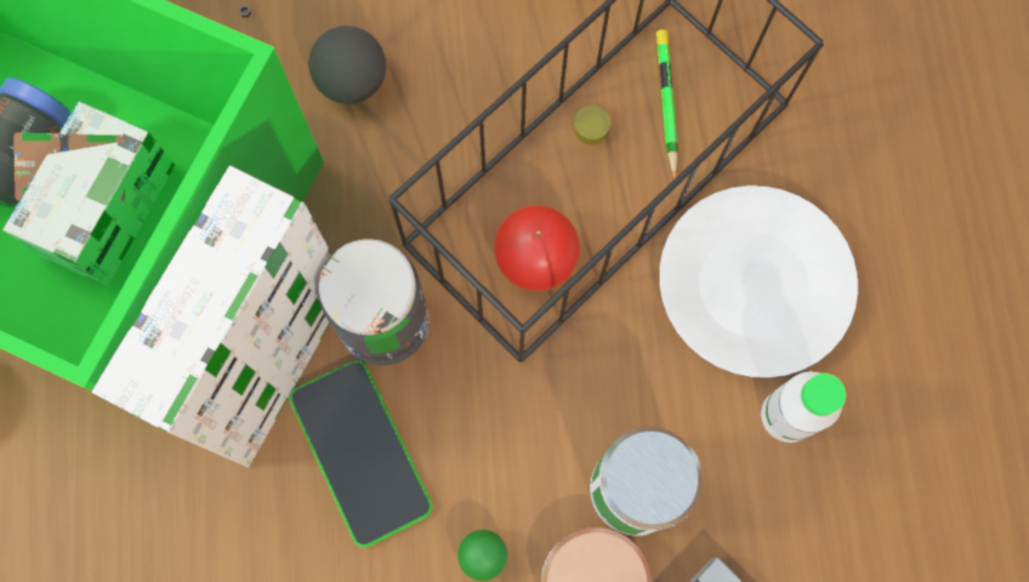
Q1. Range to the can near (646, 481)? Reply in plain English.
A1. 812 mm.

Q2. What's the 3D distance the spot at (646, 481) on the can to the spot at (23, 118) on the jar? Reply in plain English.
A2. Estimated: 584 mm.

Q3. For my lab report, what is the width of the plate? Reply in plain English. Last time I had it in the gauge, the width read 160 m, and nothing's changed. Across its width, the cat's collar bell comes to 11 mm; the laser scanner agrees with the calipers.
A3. Roughly 164 mm. The 160 m figure must have the wrong number or unit.

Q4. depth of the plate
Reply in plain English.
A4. About 960 mm.

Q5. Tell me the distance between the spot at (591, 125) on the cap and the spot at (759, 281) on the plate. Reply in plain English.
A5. About 198 mm, straight-line.

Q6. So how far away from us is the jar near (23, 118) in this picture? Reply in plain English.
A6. I'd say 929 mm.

